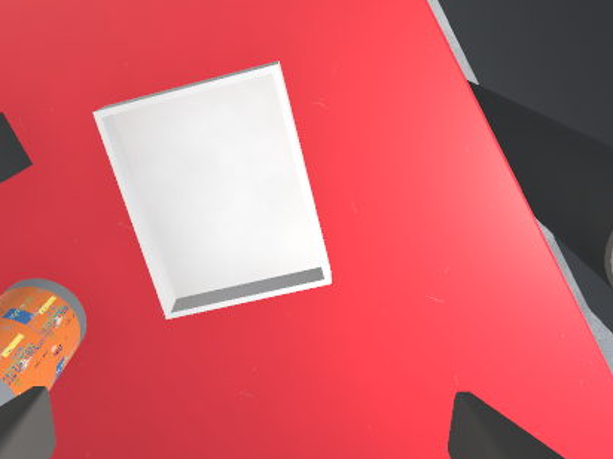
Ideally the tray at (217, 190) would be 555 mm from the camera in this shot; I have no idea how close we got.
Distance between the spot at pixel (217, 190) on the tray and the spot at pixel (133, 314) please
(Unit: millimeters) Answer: 121
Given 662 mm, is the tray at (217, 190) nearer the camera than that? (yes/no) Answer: yes
